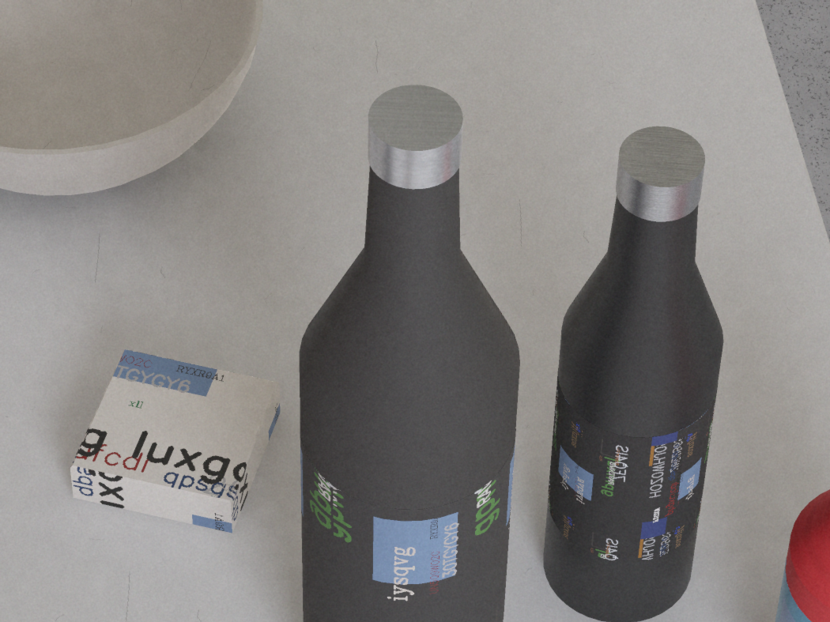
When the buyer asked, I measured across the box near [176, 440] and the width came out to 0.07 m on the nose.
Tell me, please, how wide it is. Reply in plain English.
Edge to edge, the box near [176, 440] spans 0.07 m.
